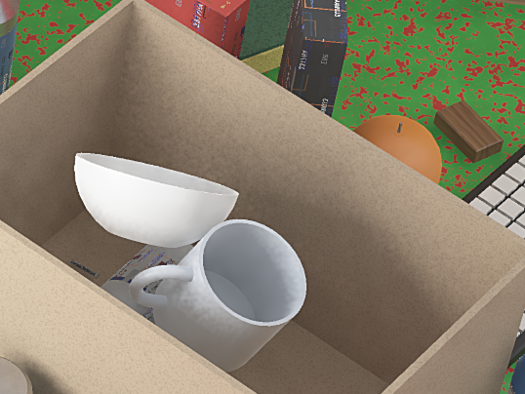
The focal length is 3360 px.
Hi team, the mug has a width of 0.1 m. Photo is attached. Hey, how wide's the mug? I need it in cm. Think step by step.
Physical size = 10.0 cm, as given
There's nothing to calculate: the width is 10.0 cm.
